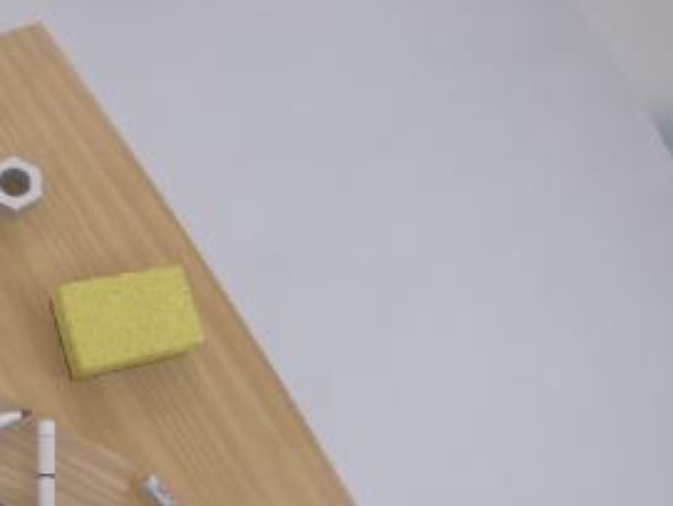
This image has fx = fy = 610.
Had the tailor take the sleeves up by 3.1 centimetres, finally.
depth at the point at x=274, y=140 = 158 centimetres
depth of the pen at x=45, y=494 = 32 centimetres
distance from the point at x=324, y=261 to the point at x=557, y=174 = 147 centimetres
